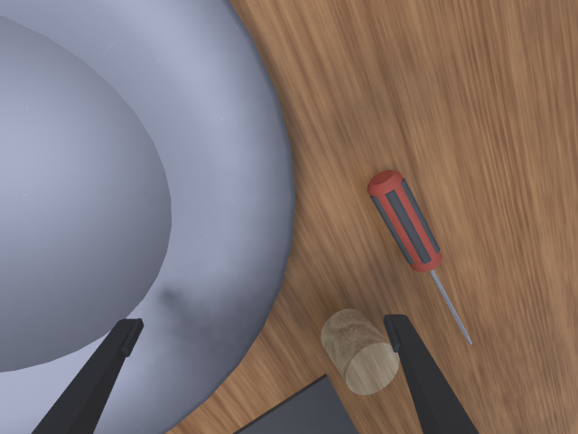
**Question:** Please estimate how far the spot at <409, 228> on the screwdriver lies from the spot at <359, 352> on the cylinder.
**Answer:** 0.07 metres

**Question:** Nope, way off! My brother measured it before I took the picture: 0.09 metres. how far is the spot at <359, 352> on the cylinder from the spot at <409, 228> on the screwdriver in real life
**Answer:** 0.09 metres

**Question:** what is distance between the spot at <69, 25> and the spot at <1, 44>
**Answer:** 0.03 metres

